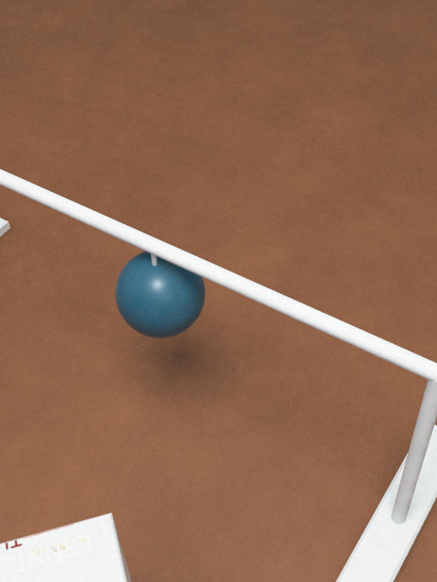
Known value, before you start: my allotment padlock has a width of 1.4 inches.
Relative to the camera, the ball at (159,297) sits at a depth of 19 inches.
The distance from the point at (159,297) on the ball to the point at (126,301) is 1 inch.
